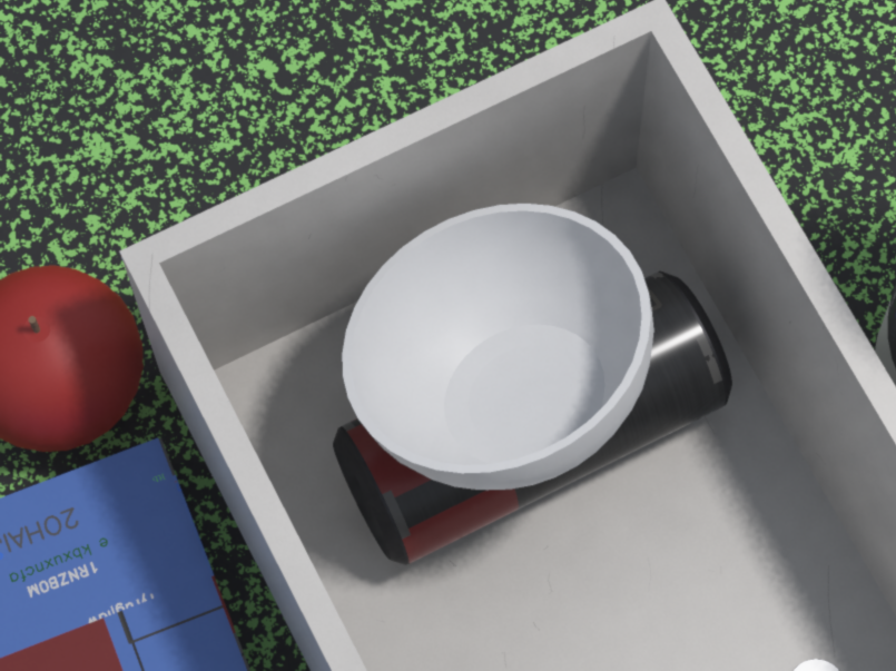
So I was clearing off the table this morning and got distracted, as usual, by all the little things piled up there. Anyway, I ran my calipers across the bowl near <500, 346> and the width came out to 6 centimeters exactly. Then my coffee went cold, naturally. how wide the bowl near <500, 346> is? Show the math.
Real span: about 6.0 cm (as stated)
There's nothing to calculate: the width is 6.0 cm.
